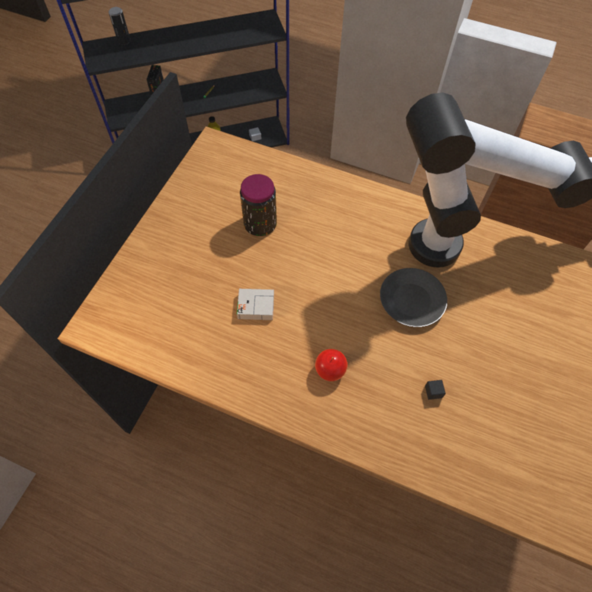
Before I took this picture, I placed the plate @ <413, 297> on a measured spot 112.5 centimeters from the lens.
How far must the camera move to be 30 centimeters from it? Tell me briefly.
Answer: That comes to 82.5 centimeters.
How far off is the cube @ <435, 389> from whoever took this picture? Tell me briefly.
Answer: The camera is 100.4 centimeters from the cube @ <435, 389>.
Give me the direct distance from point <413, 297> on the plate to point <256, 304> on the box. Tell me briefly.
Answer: I get 32.4 centimeters.
